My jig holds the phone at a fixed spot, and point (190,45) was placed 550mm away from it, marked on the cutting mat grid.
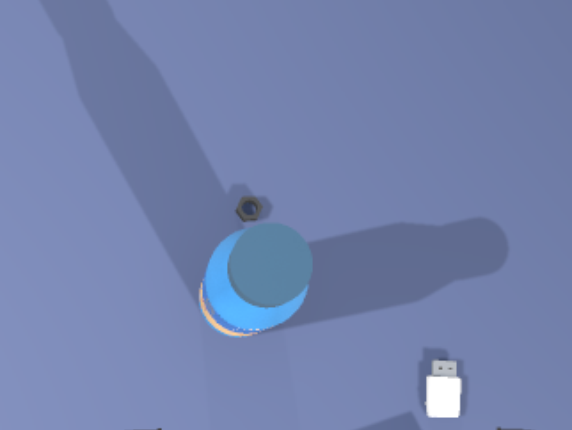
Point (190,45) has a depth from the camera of 550mm.
